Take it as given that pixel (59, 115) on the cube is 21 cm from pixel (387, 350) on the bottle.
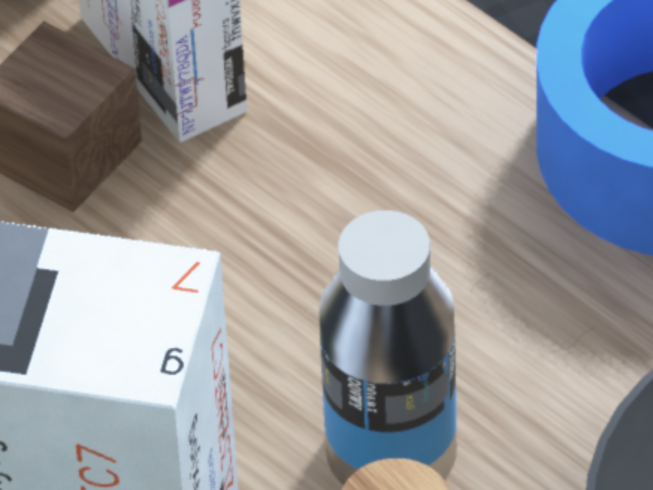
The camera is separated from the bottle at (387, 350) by 182 cm.
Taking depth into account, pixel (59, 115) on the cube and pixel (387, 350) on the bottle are 21 cm apart.
